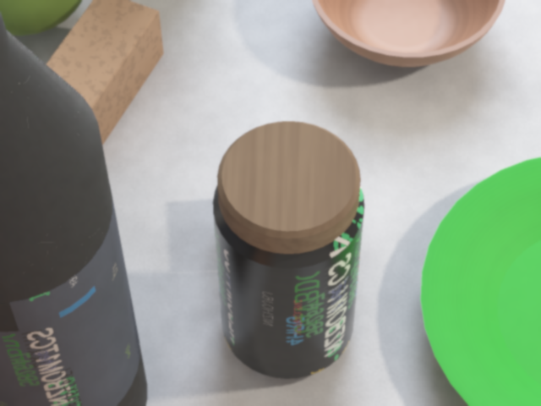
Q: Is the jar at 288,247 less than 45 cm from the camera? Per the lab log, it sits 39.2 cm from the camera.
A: yes
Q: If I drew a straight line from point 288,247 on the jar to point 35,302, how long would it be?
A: It comes to 8 cm.
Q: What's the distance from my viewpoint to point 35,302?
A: 35.2 cm.
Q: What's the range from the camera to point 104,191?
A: That's 35.1 cm.
